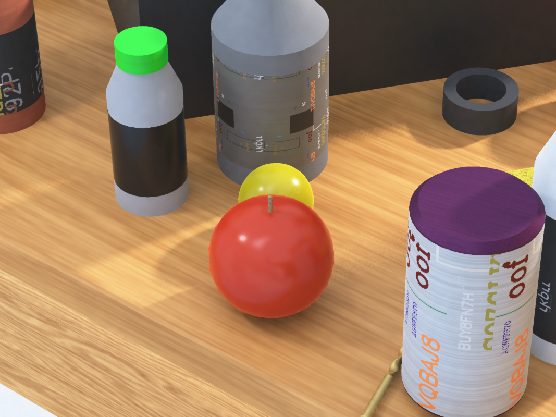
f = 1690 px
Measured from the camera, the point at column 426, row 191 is 32.7 in away.
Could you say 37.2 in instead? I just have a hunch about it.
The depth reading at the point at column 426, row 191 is 32.7 in.
